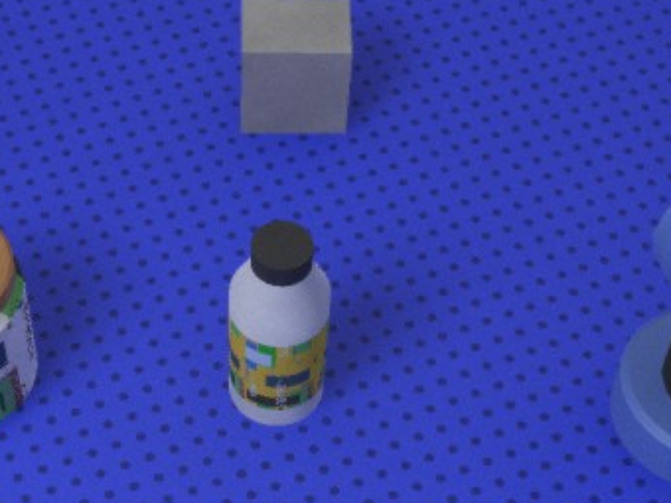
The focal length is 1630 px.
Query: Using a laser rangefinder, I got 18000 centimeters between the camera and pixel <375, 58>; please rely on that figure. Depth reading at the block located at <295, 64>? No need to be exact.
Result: Estimated at 93 centimeters.
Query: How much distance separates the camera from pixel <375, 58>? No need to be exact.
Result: That 18000 centimeters doesn't fit this picture. I'd estimate 102 centimeters.
